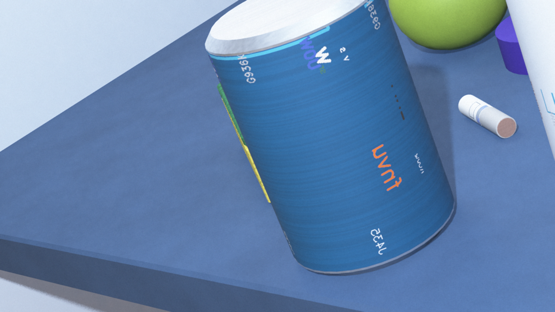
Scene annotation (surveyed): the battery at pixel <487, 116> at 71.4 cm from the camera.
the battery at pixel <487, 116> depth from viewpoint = 71.4 cm
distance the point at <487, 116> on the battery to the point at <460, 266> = 15.7 cm
